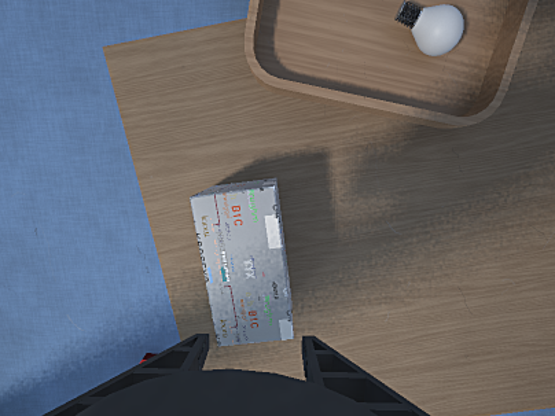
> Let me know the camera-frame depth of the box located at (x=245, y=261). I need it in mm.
approximately 199 mm
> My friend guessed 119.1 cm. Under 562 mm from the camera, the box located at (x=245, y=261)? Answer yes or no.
yes
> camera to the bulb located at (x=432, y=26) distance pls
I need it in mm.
approximately 221 mm
